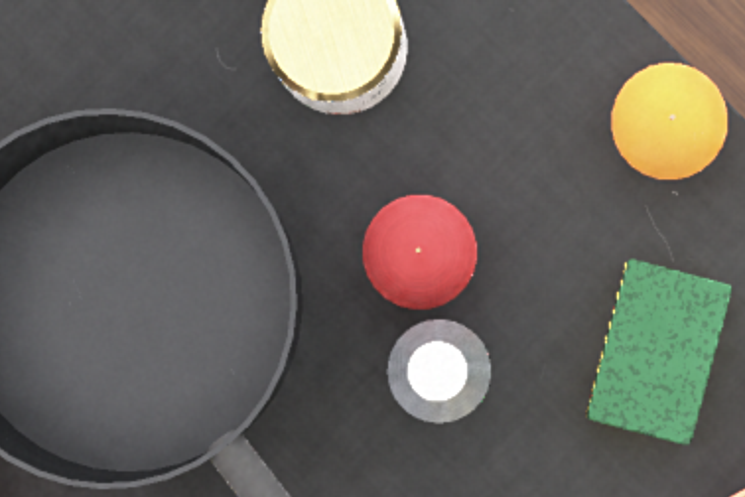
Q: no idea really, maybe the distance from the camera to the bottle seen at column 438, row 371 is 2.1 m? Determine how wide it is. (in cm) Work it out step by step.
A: Depth ≈ 198.7 cm
Edge pixels: (389, 370), (489, 370)
Size in the image = 489 - 389 = 100 px
Focal length ≈ 3810 px
Physical size = depth * size in the image / focal length = 198.7 * 100 / 3810 = 5.2 cm
